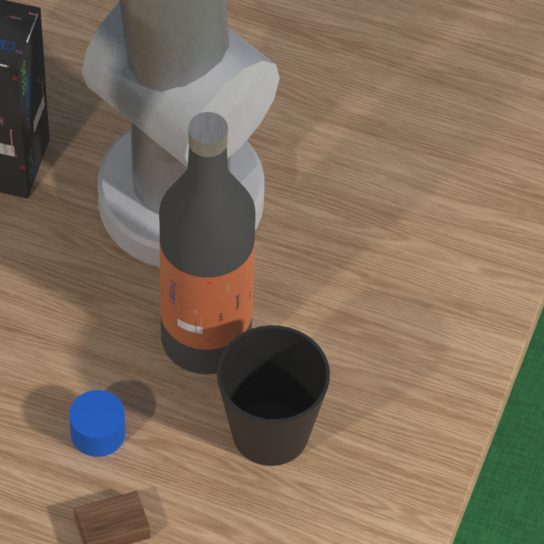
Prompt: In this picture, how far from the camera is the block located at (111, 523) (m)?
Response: About 2.38 meters

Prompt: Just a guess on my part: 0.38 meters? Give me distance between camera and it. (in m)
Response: About 2.38 meters

